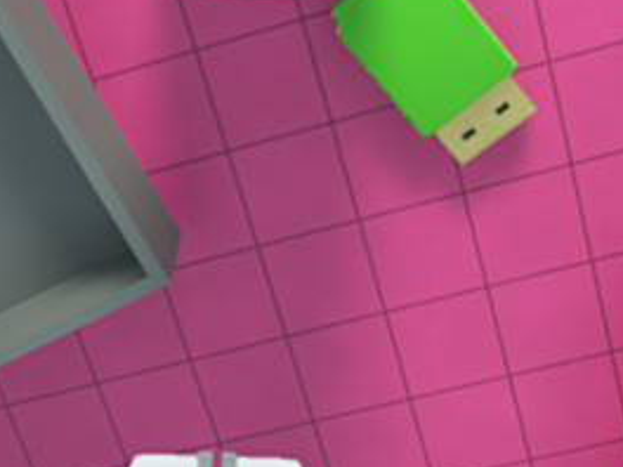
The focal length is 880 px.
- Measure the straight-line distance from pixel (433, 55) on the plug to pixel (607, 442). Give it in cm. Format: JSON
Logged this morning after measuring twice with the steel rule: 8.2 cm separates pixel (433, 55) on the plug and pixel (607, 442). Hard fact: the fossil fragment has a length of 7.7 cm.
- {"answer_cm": 8.2}
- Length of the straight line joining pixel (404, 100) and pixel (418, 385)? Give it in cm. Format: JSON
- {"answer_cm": 5.6}
